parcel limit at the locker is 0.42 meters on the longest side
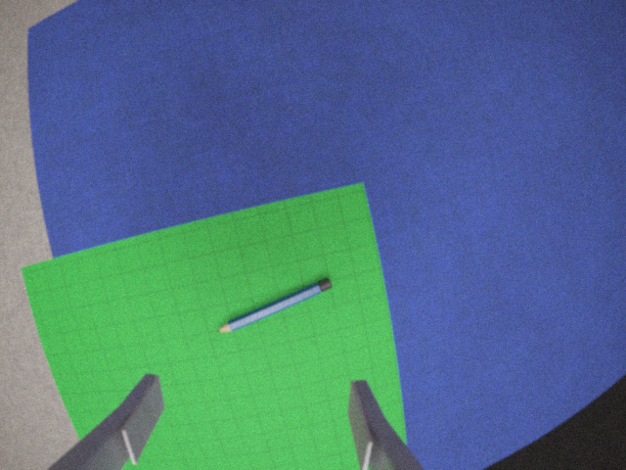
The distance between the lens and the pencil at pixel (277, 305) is 0.227 meters.
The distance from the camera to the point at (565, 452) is 0.451 meters.
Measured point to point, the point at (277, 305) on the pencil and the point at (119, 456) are 0.15 meters apart.
